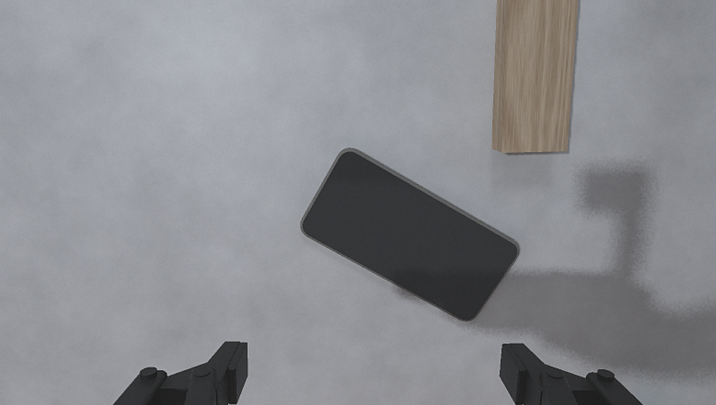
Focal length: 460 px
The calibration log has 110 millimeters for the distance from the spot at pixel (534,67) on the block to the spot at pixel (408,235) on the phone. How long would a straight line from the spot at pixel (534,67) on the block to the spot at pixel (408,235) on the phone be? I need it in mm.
110 millimeters
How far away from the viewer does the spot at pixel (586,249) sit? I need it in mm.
268 millimeters
